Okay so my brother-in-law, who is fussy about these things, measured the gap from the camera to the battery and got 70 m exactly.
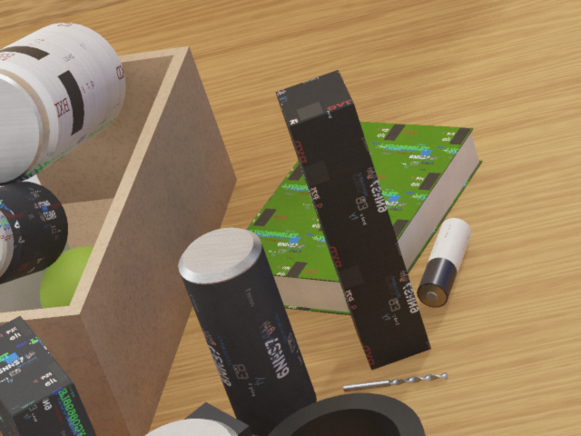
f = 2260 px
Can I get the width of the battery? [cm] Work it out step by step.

70 m can't be right, so I'll go by the picture.
Depth ≈ 150.3 cm
Edges: (430, 257), (459, 268)
Span in pixels = √((459 − 430)² + (268 − 257)²) = 31 px
True span = depth × span in pixels ÷ focal length = 150.3 × 31 ÷ 2260 = 2.1 cm
